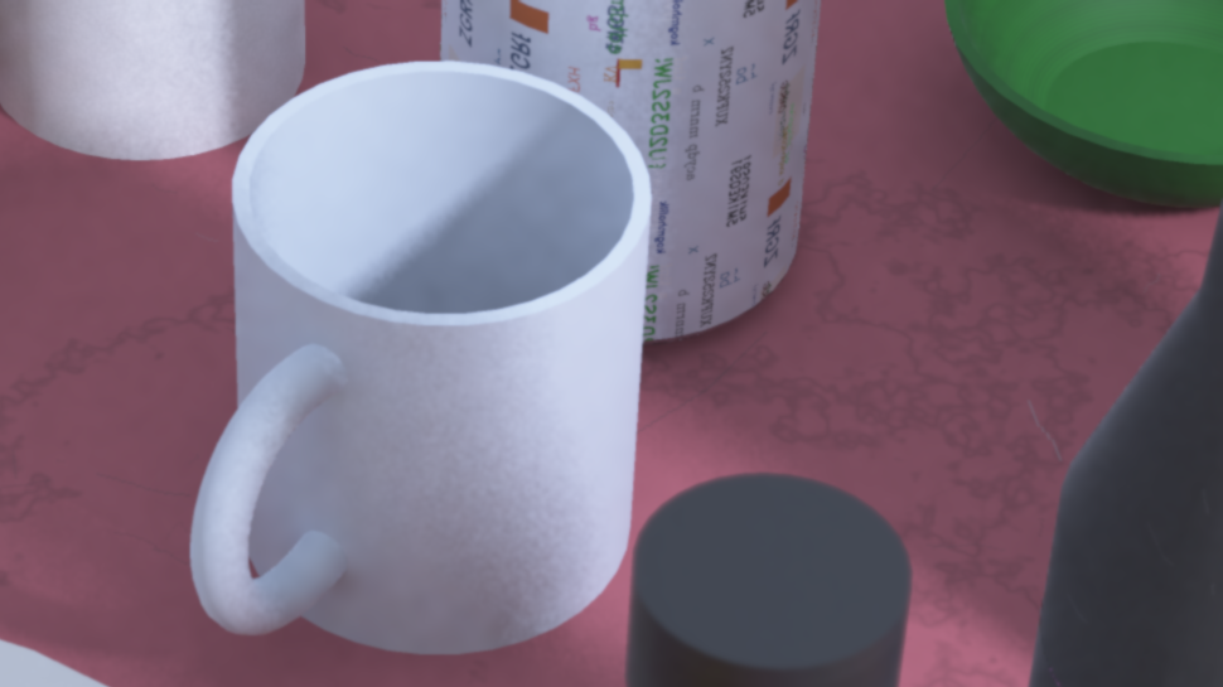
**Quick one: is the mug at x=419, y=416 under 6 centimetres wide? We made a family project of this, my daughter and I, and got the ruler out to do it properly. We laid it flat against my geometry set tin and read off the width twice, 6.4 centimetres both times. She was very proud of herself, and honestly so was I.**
nope

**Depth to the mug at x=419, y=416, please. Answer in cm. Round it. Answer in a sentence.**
The depth is 71 centimetres.

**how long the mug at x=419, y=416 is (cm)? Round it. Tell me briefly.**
Around 11 centimetres, longest side.

